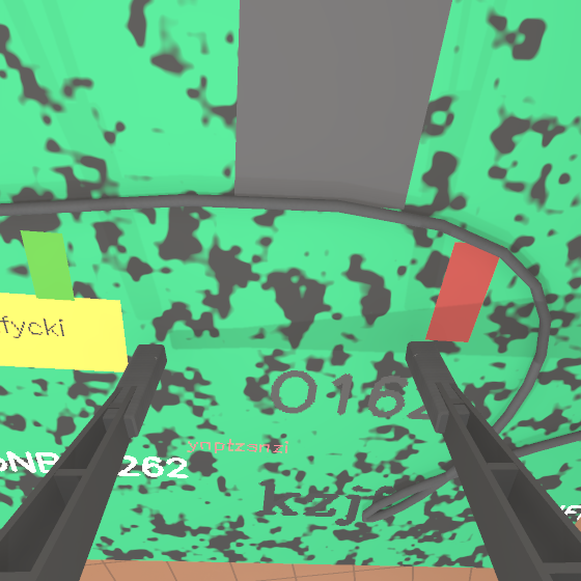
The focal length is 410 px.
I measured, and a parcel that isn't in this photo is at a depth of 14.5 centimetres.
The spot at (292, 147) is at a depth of 10.5 centimetres.
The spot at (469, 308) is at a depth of 13 centimetres.
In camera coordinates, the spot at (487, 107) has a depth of 10.1 centimetres.
